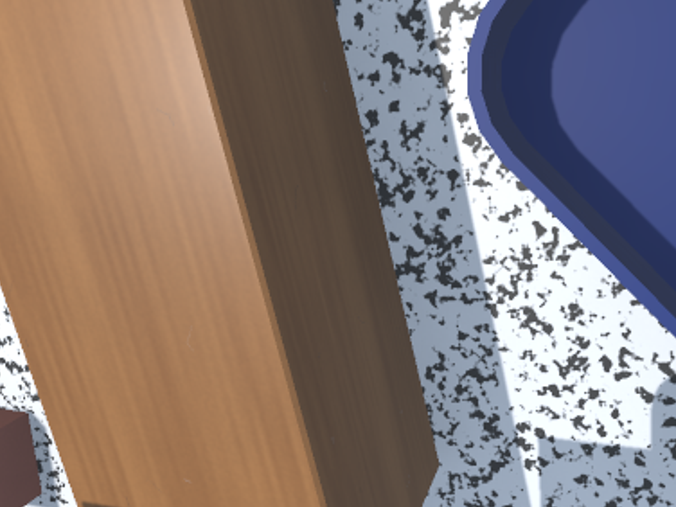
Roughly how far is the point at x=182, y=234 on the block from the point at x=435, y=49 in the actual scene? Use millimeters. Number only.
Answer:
66
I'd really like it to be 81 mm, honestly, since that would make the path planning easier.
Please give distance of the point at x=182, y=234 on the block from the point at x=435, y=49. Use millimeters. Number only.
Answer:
66
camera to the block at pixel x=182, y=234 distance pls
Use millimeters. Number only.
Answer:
98
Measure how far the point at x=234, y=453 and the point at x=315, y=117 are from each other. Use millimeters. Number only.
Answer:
58
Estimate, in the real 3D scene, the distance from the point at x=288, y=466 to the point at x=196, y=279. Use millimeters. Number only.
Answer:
30
